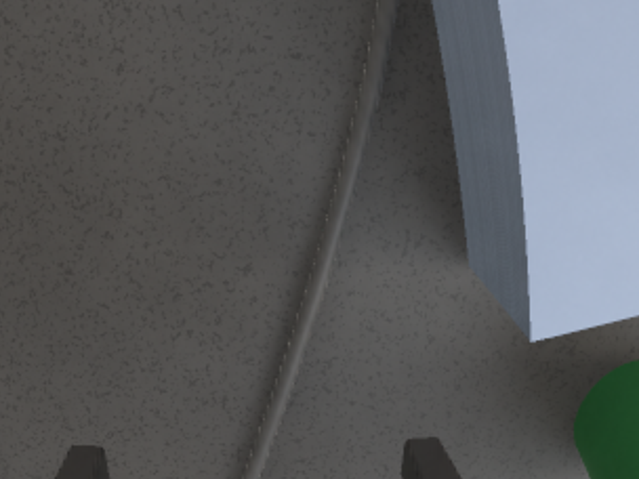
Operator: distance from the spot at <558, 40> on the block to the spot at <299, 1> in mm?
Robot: 77 mm
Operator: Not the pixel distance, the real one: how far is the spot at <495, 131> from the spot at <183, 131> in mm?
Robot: 89 mm
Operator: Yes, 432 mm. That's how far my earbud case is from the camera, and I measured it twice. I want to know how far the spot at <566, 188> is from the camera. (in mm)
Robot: 141 mm
